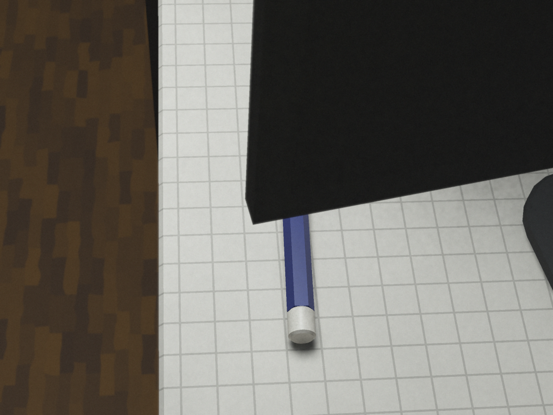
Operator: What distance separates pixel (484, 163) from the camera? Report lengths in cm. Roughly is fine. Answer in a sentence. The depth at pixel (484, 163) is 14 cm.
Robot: That's given as 14 cm.
